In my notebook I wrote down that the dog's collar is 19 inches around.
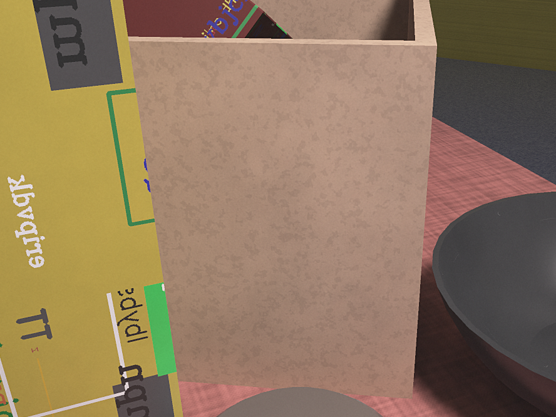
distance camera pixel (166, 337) About 9 inches
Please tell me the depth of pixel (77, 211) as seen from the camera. About 7.8 inches
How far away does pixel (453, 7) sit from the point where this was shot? About 132.5 inches
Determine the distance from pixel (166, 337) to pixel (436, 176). About 14.3 inches
